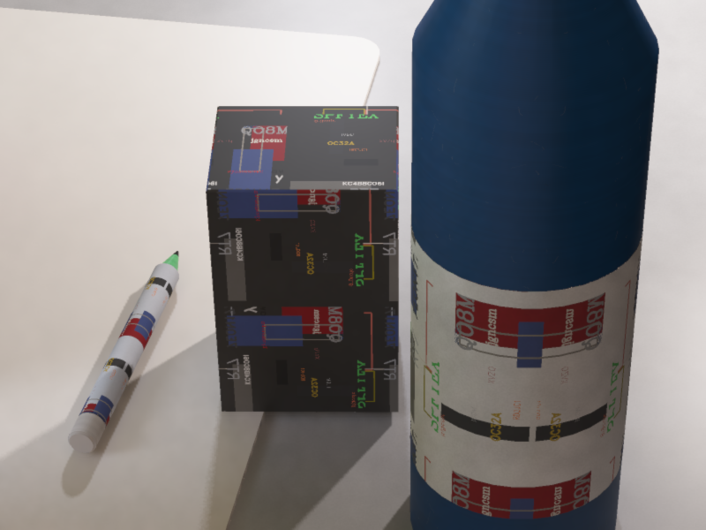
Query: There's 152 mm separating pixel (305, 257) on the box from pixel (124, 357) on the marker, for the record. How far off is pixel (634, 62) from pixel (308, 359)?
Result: 328 mm
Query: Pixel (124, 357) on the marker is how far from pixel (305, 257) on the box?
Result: 152 mm
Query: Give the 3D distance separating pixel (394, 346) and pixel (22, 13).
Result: 544 mm
